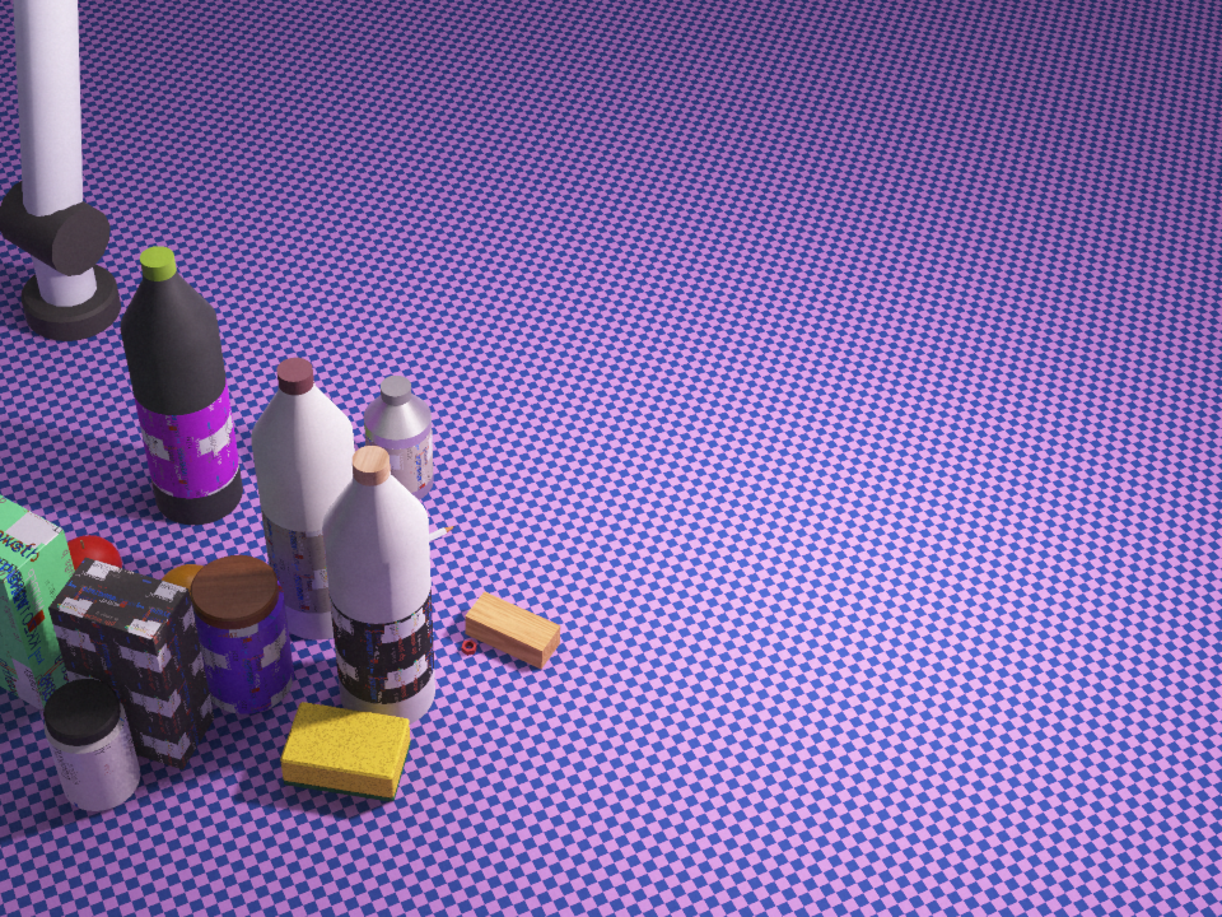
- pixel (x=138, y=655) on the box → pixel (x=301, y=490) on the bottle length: 0.19 meters
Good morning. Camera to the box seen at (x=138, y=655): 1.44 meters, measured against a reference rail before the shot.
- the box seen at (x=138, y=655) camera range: 1.44 meters
